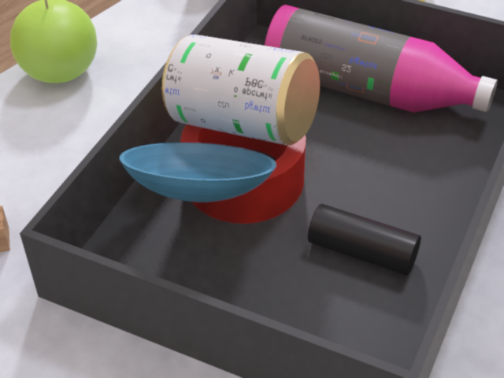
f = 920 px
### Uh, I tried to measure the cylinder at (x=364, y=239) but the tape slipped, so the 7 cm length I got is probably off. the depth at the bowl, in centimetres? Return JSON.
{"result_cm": 74}

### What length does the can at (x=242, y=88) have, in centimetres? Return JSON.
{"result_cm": 13}

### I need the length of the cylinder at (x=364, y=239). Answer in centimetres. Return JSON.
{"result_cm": 9}

